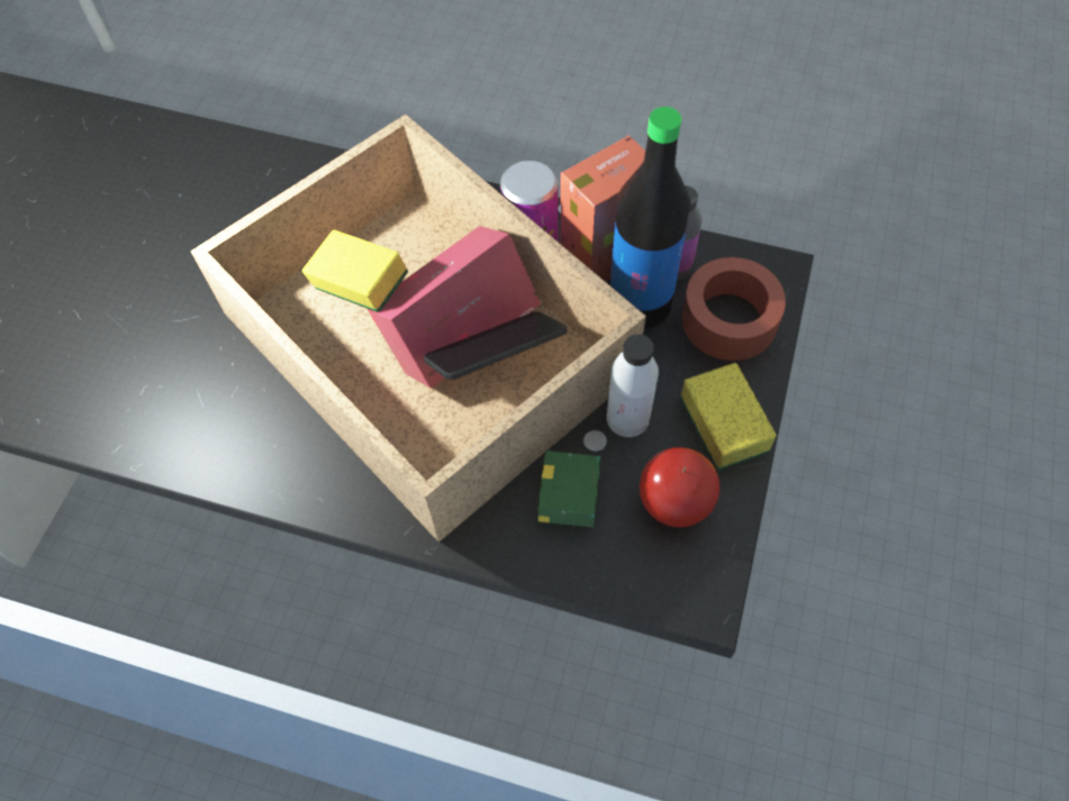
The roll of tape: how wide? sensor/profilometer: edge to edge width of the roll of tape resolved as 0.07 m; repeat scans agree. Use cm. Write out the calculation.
Physical size = 7.0 cm (given)
There's nothing to calculate: the width is 7.0 cm.
